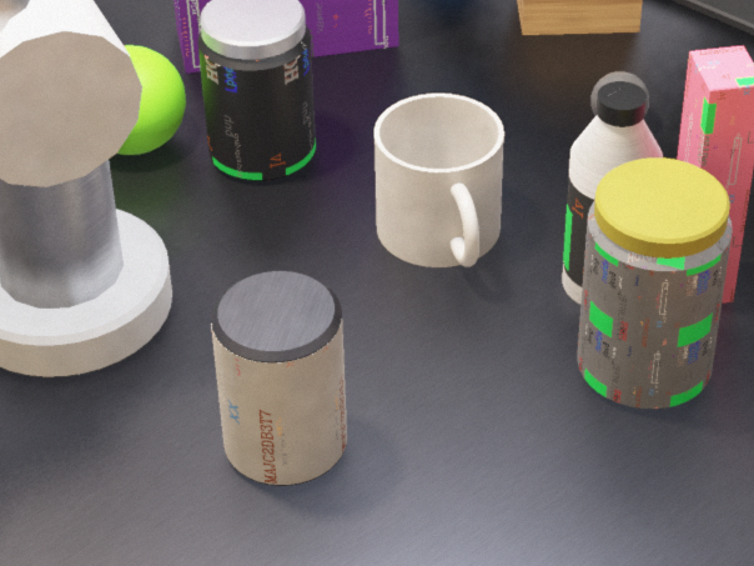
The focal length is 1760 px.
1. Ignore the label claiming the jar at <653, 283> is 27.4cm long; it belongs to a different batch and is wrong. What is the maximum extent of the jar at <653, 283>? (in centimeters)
Maybe 15.4cm.
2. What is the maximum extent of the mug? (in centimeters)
Looks like 11.8cm.
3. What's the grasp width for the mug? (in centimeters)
Approximately 8.3cm.
